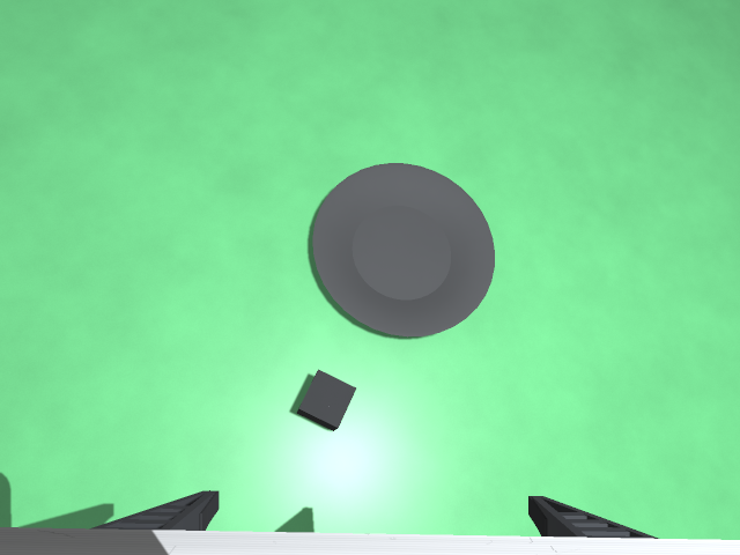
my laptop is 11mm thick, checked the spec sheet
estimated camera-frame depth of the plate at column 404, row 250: 442mm
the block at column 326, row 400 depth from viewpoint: 370mm
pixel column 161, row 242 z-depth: 415mm
